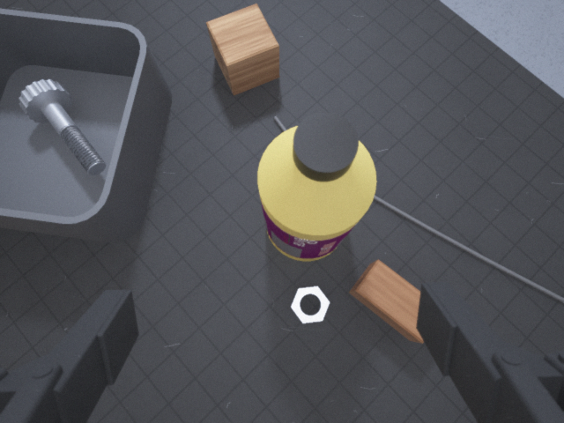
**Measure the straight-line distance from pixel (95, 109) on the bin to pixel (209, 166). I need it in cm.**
11.9 centimetres

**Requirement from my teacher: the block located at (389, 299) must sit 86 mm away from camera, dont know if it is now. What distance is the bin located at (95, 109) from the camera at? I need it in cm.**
35 centimetres

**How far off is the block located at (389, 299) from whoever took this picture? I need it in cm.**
27.9 centimetres

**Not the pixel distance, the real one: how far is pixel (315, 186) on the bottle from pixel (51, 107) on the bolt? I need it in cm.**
25.6 centimetres

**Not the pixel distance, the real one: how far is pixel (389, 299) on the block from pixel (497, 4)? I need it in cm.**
121.2 centimetres

